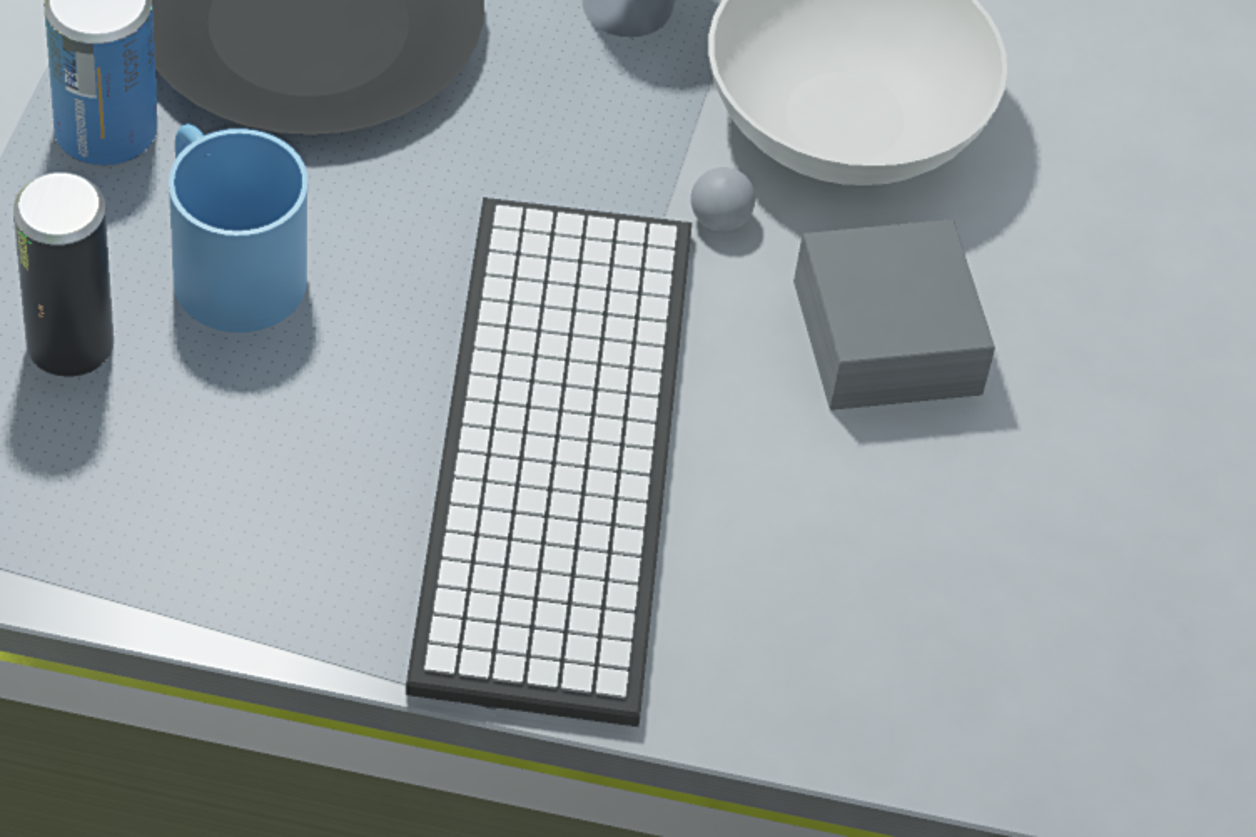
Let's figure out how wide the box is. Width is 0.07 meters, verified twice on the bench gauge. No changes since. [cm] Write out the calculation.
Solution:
Physical span = 7.0 cm, as given
No estimate is needed, so the answer is 7.0 cm.
